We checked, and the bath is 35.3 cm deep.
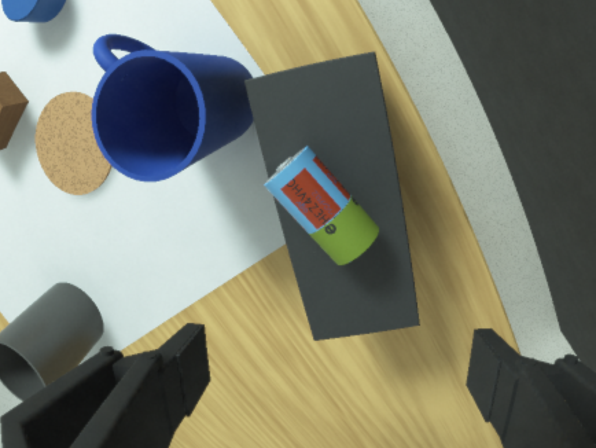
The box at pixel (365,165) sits 18.5 cm from the camera.
